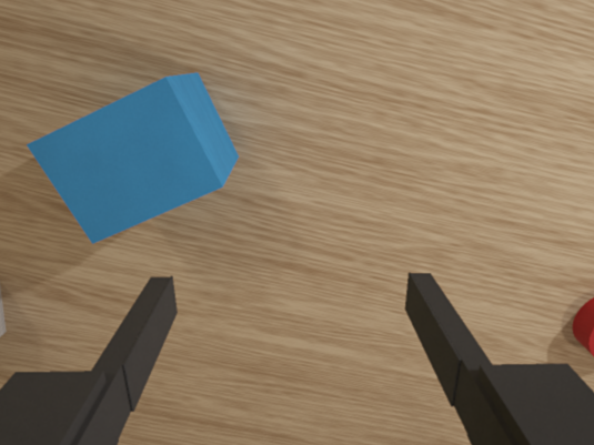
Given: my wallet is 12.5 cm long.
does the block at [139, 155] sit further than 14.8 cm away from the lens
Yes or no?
Yes.

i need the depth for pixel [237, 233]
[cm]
The camera depth at pixel [237, 233] is 28.4 cm.

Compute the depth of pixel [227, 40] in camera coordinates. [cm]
The depth of pixel [227, 40] is 24.3 cm.

